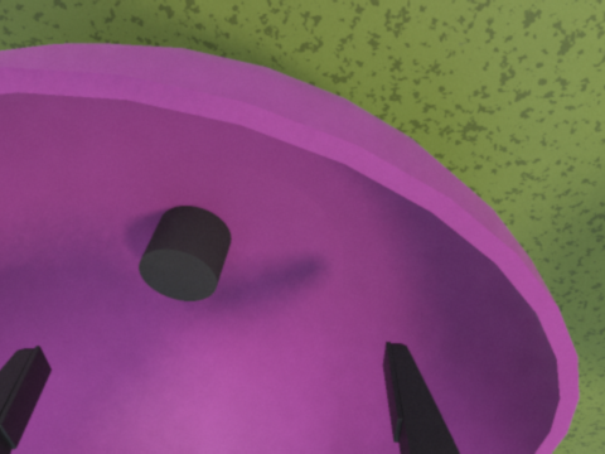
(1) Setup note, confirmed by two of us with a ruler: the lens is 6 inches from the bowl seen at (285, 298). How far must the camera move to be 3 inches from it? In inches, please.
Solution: 3
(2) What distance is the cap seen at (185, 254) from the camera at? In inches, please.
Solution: 5
